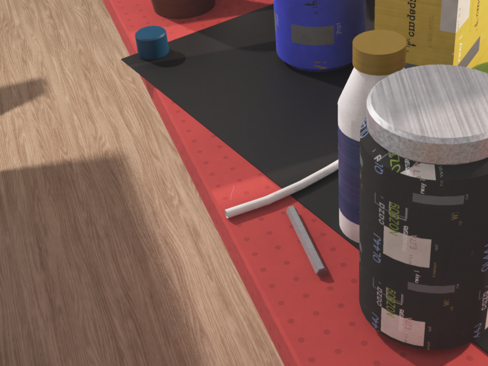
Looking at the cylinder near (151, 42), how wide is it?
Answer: about 2.8 cm
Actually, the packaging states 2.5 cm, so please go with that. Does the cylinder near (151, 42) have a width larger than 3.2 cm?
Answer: no
